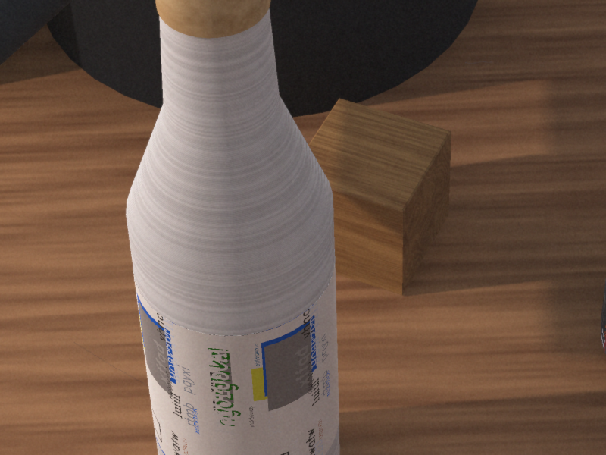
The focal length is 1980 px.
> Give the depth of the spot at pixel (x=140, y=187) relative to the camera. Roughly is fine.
56 cm
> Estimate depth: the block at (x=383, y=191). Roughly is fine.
70 cm
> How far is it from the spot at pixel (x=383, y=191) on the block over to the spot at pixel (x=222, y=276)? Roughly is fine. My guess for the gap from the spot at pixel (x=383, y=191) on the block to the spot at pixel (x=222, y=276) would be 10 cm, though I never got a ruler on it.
16 cm
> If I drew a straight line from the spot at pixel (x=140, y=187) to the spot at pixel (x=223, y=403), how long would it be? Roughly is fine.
7 cm
